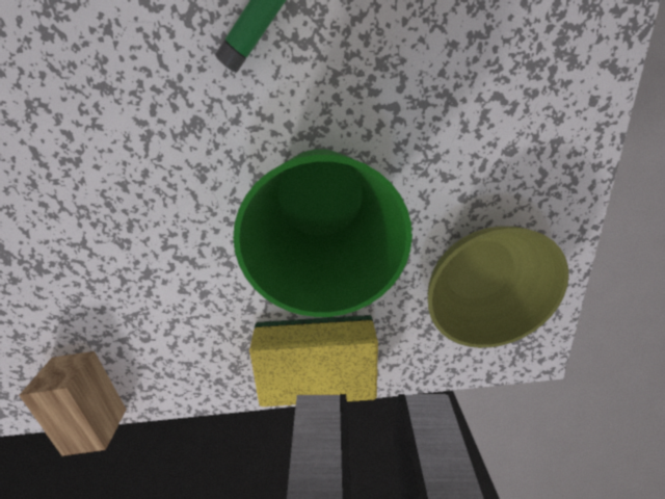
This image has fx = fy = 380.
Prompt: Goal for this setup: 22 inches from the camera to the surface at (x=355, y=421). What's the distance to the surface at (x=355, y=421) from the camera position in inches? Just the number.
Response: 27.1

